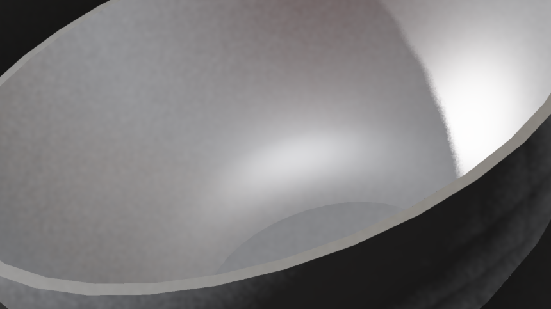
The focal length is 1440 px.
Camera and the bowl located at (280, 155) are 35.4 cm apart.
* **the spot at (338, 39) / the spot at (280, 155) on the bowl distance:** 3.2 cm
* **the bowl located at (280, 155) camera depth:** 35.4 cm
